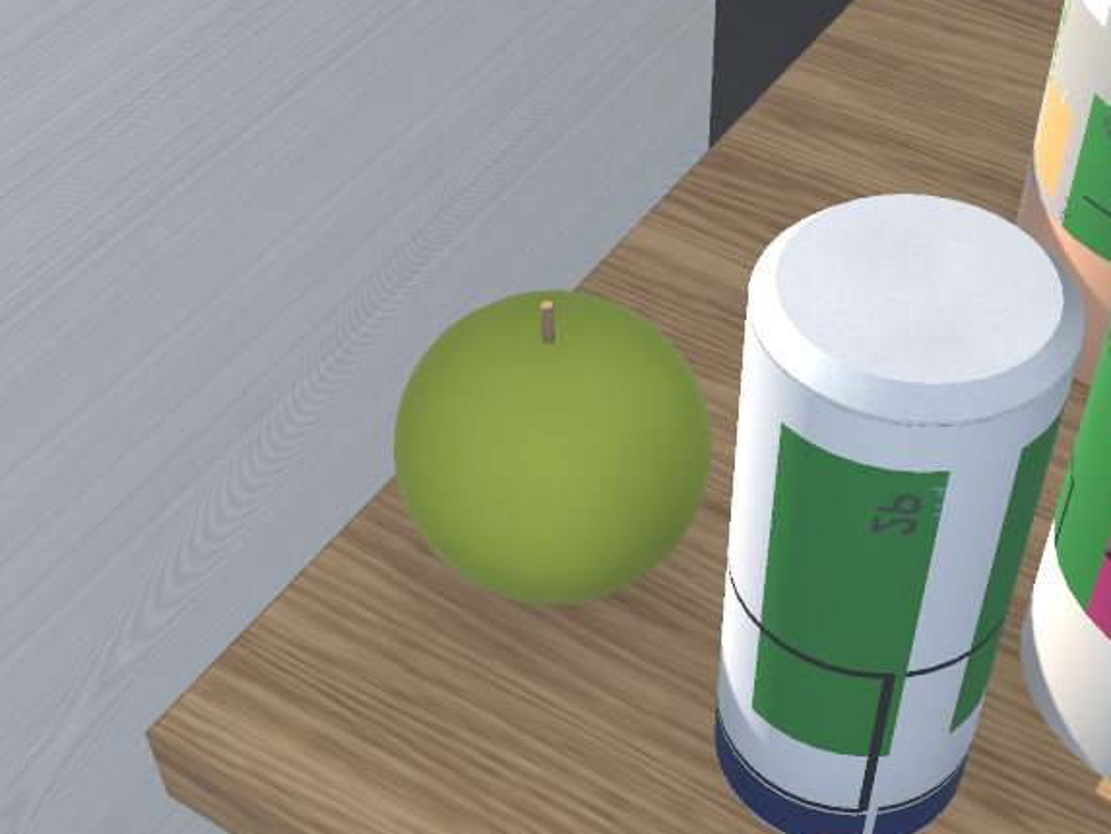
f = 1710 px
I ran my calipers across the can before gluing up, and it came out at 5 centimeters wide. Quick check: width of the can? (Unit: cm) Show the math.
Actual size = 5.0 cm (from the question)
Answer: 5.0 cm
